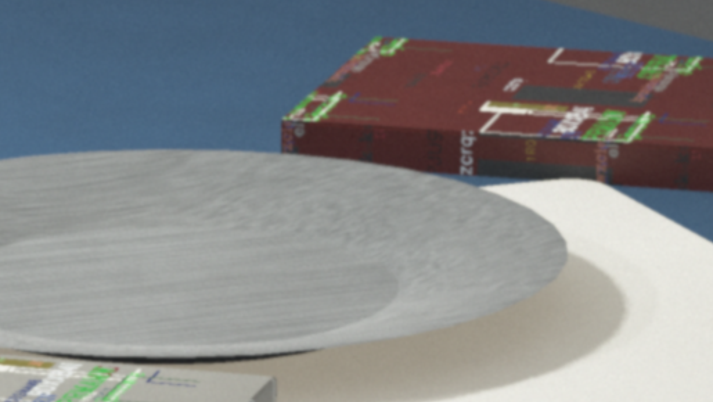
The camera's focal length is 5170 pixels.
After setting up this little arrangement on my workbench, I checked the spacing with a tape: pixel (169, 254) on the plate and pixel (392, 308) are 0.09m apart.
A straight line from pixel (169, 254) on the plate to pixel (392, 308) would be 0.09m long.
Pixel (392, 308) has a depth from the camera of 1.47m.
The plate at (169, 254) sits 1.53m from the camera.
